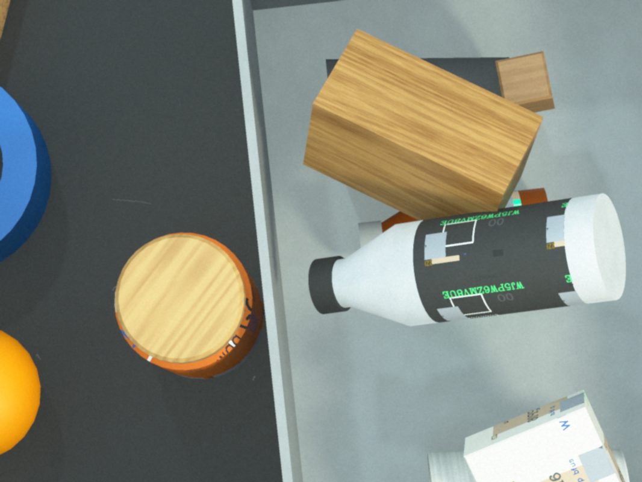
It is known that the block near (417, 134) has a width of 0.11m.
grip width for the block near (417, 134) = 0.11m
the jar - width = 0.07m
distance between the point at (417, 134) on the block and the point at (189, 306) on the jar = 0.143m
